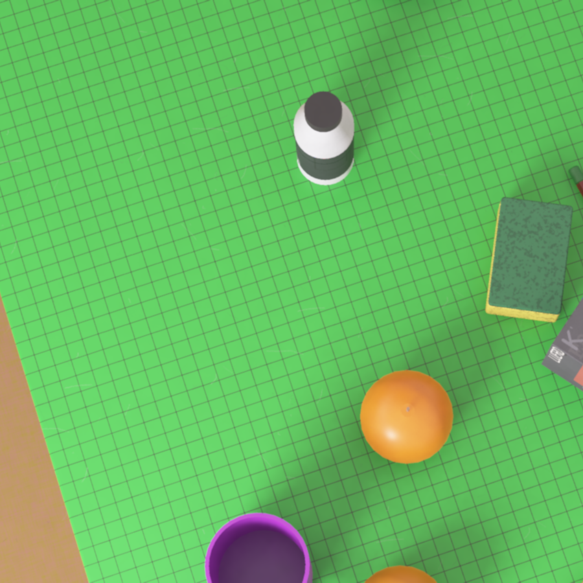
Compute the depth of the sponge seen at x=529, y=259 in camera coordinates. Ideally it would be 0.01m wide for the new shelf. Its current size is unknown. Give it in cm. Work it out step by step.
Real size ≈ 6.1 cm
Opposite edges: (492, 255), (566, 264)
Apparent size = √((566 - 492)² + (264 - 255)²) = 75 px
Focal length ≈ 1980 px
Depth = focal length × real size / apparent size = 1980 × 6.1 / 75 = 161.0 cm
